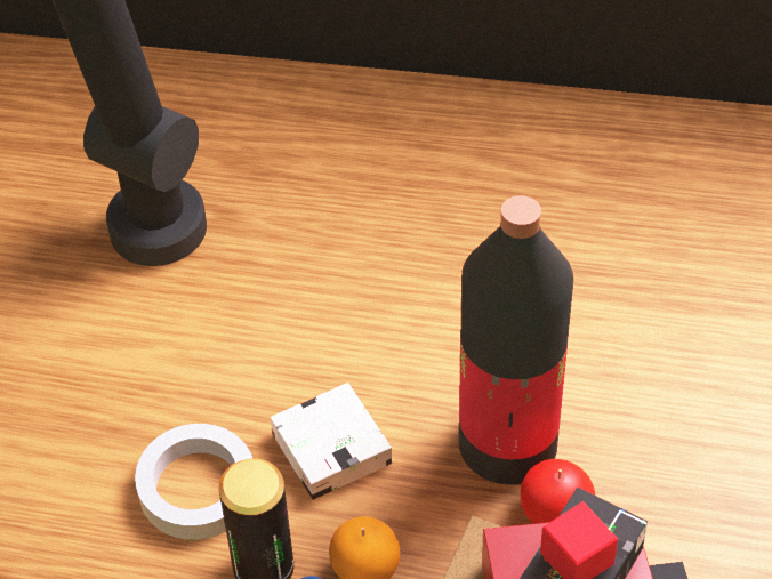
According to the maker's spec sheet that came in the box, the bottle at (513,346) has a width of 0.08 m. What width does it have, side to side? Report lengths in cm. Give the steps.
Actual span = 8.0 cm (from the question)
No estimate is needed, so the answer is 8.0 cm.
